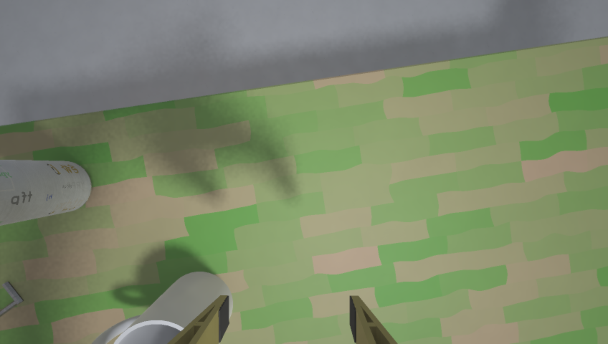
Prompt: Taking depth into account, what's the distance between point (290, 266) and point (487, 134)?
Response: About 26.4 cm

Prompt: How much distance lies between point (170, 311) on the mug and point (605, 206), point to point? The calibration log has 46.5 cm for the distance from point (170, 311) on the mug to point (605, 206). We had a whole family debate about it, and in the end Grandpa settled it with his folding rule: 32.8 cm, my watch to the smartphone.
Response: 46.5 cm

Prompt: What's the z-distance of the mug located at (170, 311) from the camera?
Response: About 21.4 cm

